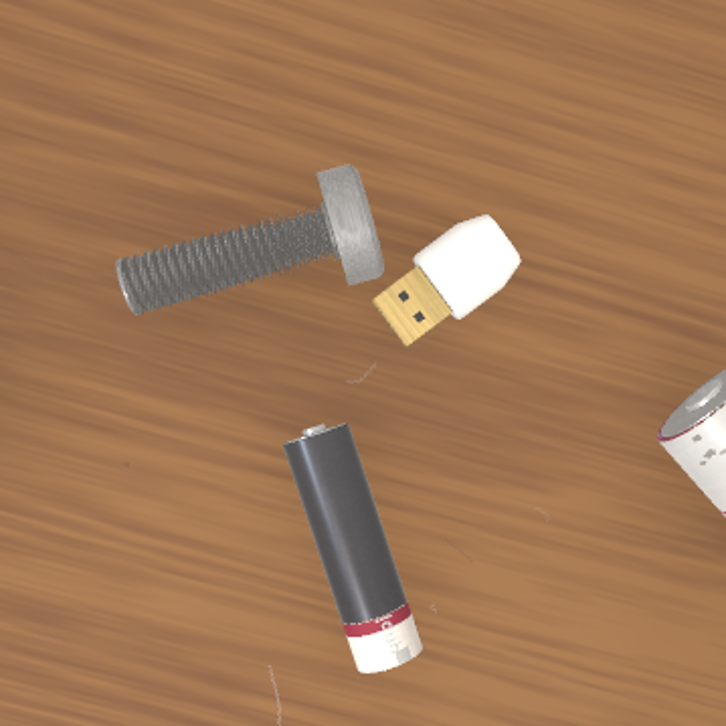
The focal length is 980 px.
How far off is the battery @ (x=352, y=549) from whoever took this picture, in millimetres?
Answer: 194
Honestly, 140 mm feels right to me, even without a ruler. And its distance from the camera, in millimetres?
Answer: 194
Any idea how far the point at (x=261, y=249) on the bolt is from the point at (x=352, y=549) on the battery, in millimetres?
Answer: 62
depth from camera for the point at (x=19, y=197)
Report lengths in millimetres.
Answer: 211
